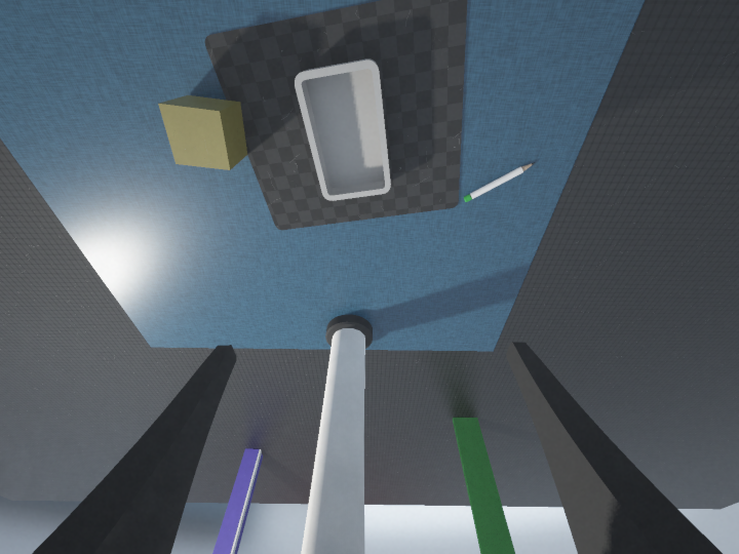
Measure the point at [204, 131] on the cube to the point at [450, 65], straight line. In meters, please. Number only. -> 0.264
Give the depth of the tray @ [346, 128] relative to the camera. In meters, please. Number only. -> 0.345
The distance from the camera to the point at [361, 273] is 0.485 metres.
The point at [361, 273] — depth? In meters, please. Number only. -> 0.485
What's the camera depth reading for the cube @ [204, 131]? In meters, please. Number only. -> 0.298
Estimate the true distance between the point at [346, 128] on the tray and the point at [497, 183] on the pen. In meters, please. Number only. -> 0.203
